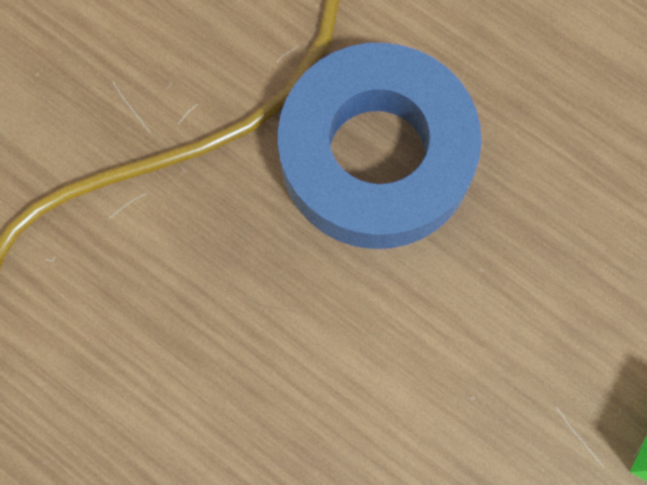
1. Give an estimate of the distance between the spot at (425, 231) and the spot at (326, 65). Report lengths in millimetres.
Roughly 63 mm in a straight line.
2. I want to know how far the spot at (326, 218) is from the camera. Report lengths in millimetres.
Its depth is about 312 mm.
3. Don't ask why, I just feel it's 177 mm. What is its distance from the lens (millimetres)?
About 312 mm.
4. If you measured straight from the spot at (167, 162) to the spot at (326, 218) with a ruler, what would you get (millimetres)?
The distance is about 60 mm.
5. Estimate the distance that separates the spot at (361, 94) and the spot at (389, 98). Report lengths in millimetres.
Approximately 11 mm.
